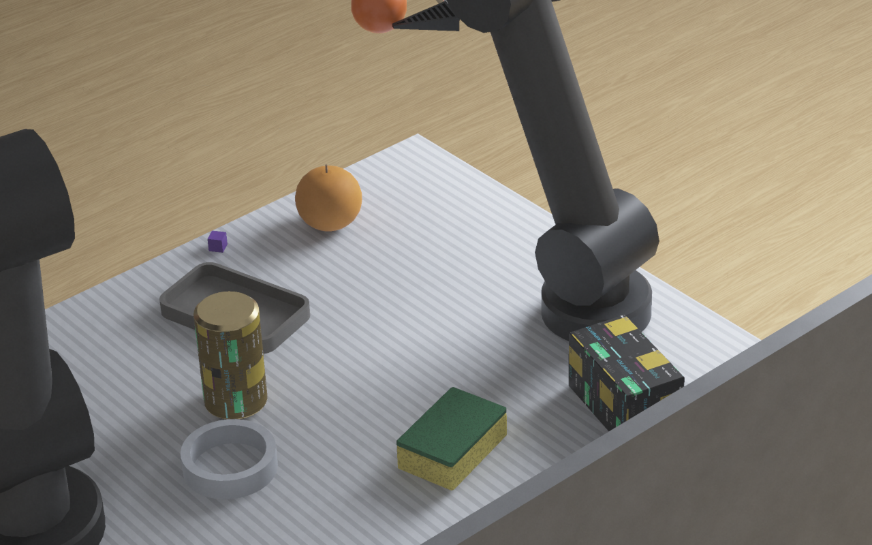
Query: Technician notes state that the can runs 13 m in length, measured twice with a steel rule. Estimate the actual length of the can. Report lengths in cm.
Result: About 13 centimeters, going by the photo. Is 13 m a typo?
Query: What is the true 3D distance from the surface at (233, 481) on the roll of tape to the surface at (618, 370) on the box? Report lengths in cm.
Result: roughly 40 centimeters
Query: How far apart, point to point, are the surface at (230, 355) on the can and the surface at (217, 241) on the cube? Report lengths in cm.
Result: roughly 32 centimeters
